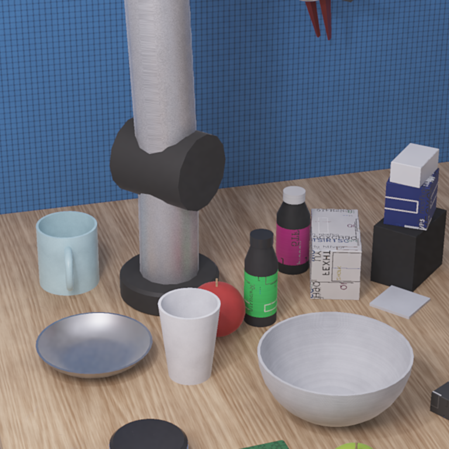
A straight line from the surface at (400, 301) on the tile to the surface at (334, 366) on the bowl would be 0.2 m long.
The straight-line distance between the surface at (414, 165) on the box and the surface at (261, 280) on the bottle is 0.25 m.
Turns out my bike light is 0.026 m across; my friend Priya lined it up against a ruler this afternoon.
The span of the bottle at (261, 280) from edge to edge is 0.04 m.
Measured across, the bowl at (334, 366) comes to 0.17 m.
